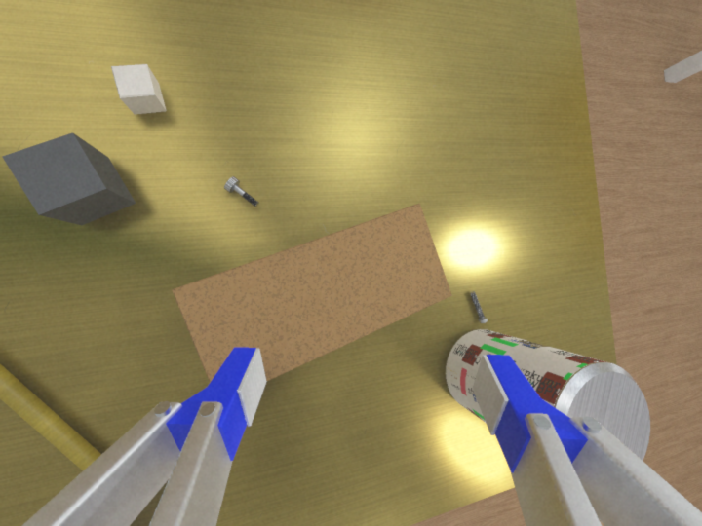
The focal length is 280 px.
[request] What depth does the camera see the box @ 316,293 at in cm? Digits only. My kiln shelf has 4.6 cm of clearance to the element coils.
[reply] 18.6
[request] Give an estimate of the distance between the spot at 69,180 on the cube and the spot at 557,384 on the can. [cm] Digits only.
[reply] 30.4
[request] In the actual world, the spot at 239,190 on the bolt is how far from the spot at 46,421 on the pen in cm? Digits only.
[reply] 19
